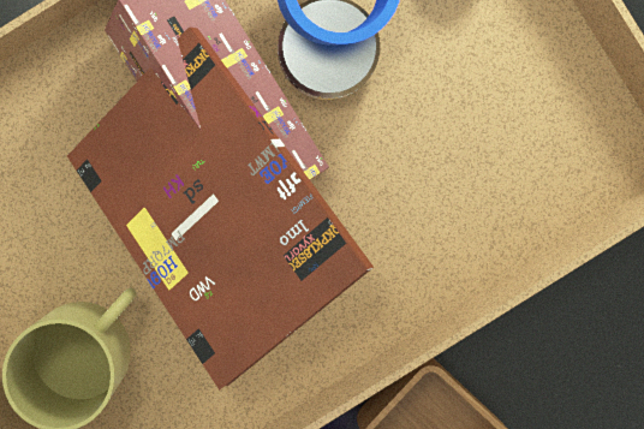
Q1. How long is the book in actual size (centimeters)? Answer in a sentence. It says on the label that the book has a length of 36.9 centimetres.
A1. The overall length of the book works out to 36.9 centimetres.

